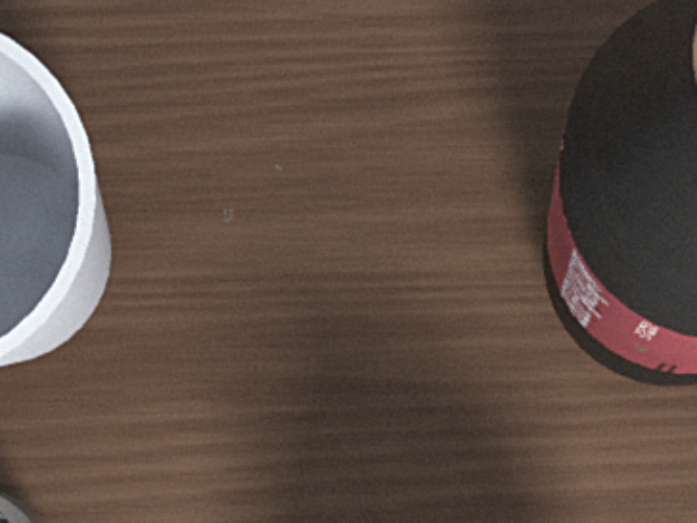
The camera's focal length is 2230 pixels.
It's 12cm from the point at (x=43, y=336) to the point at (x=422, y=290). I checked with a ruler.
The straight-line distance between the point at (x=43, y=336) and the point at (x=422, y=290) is 12cm.
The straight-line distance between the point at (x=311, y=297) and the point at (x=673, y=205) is 22.4cm.
